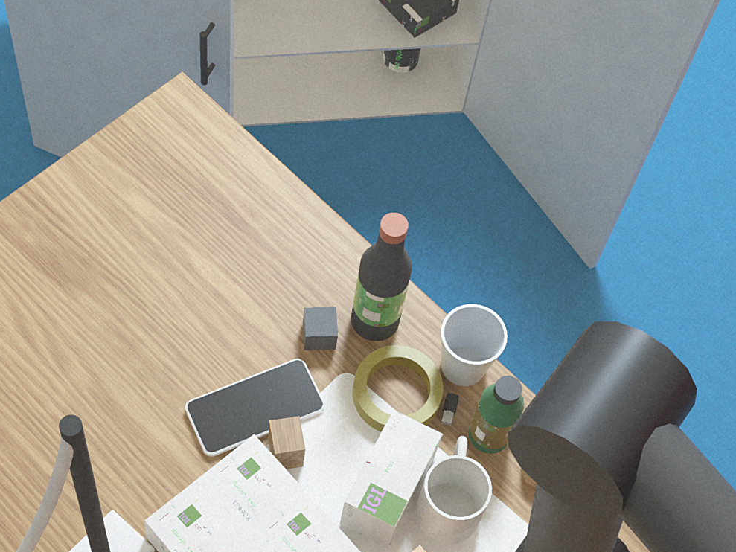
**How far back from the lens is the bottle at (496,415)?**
64 inches.

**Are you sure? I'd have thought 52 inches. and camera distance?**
64 inches.

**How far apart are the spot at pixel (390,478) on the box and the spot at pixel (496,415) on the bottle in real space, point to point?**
5.4 inches.

